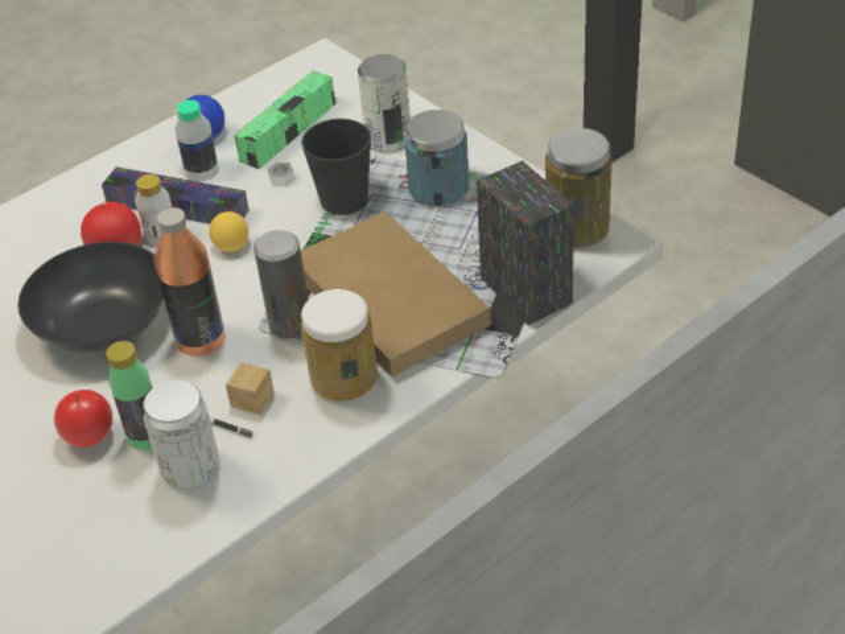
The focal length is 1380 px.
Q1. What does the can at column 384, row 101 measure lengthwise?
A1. Around 0.13m, longest side.

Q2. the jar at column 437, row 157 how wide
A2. Something like 0.08m.

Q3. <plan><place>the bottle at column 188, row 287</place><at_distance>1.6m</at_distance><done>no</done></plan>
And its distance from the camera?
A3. The camera is 1.58m from the bottle at column 188, row 287.

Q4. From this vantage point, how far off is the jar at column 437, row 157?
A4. 1.77m from the camera.

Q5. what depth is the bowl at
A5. Roughly 1.74m from the viewpoint.

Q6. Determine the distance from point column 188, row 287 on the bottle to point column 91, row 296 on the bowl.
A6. Approximately 0.22m.

